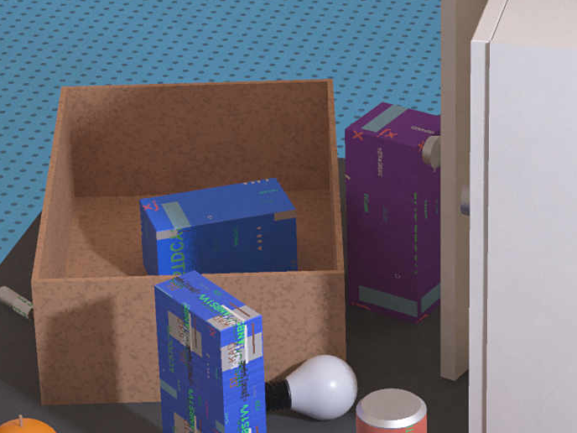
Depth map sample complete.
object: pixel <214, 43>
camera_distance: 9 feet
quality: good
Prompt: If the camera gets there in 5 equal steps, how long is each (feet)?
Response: 1.8 feet

